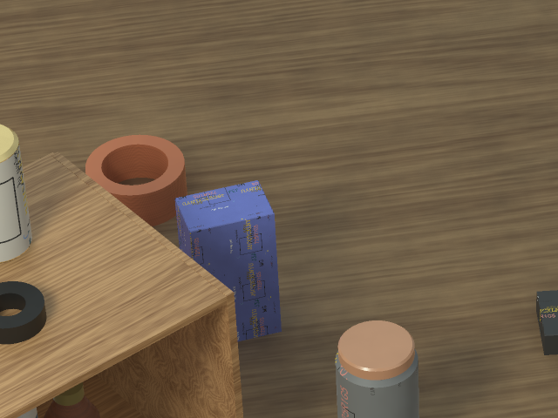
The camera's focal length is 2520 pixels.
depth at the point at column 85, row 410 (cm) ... 241
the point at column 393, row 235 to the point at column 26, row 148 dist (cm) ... 46
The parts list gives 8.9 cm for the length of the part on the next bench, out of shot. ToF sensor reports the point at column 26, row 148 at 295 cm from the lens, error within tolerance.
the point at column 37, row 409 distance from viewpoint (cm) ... 259
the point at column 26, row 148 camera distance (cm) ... 295
